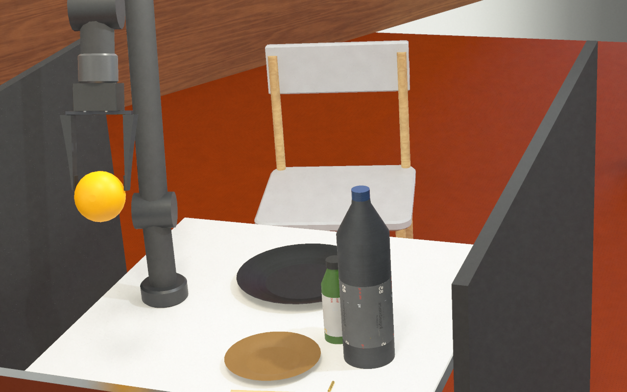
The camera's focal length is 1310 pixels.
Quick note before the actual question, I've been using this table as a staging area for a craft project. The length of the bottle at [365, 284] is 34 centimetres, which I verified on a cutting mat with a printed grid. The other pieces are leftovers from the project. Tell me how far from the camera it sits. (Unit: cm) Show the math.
True size = 34.0 cm (given)
Edges: (359, 186), (371, 368)
Size in pixels = √((371 - 359)² + (368 - 186)²) = 182 px
Depth = focal length × true size / size in pixels = 1310 × 34.0 / 182 = 244.7 cm
